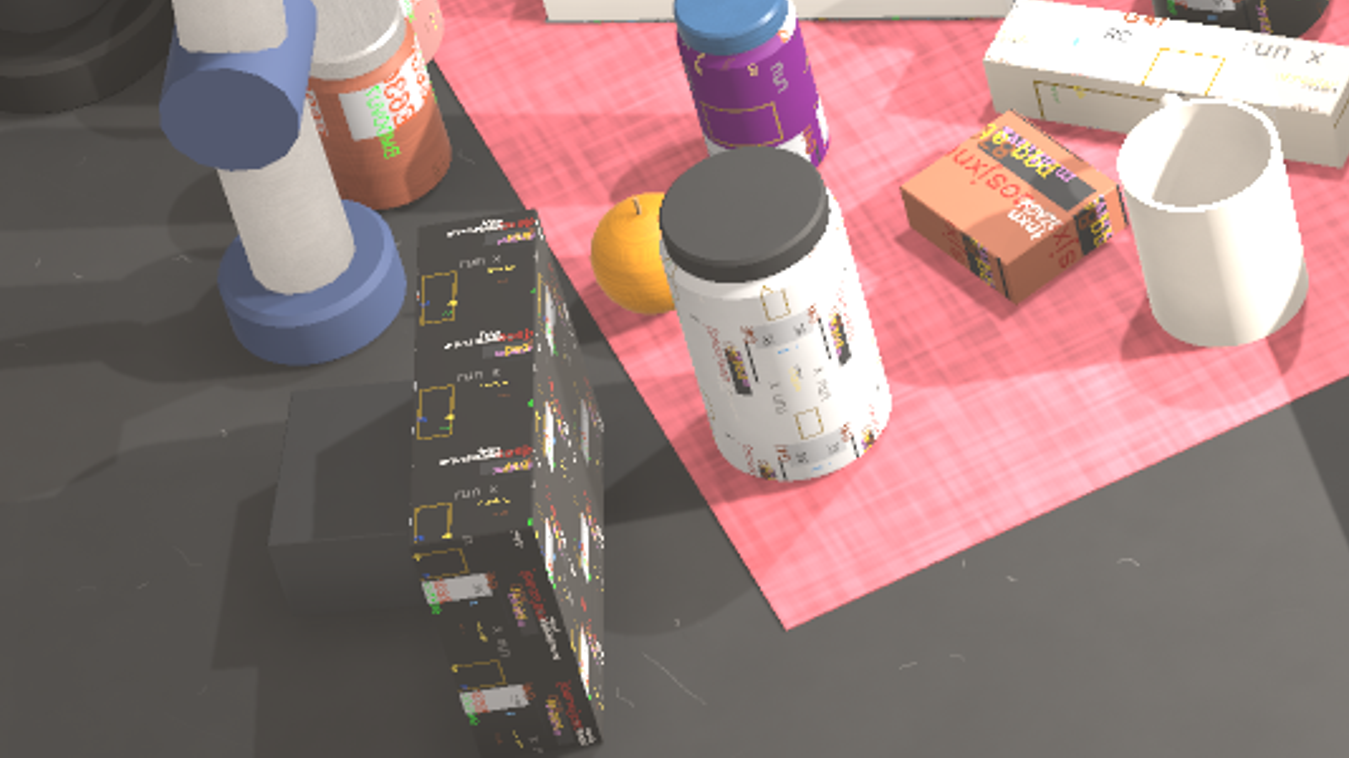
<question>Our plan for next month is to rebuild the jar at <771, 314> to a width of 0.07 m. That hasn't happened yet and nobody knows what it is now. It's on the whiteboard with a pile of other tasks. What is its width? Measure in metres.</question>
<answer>0.09 m</answer>
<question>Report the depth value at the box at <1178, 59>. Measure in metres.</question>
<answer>3.47 m</answer>
